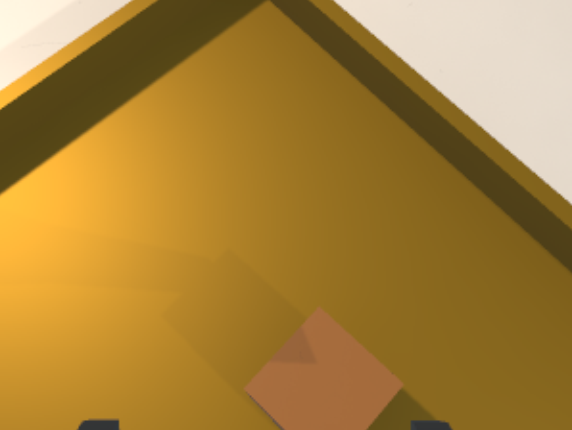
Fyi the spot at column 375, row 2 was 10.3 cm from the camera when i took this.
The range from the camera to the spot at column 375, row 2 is 10.3 cm.
